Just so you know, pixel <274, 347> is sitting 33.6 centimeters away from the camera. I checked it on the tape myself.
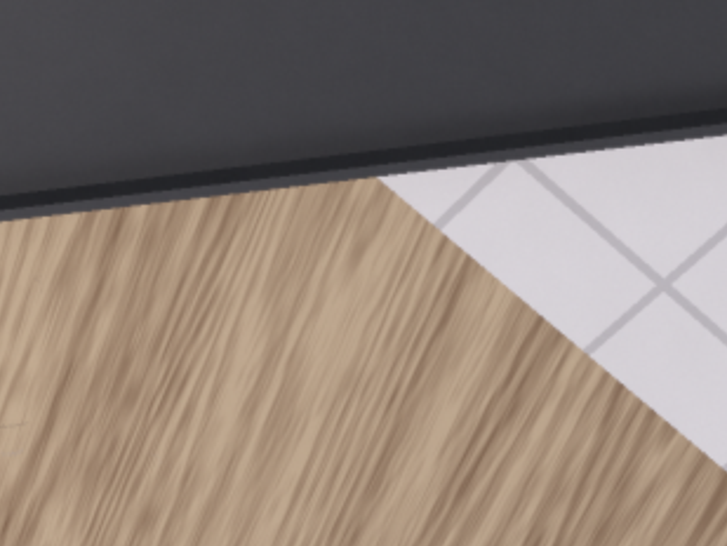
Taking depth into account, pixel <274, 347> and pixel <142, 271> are 3.5 centimeters apart.
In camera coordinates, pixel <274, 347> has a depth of 33.6 centimeters.
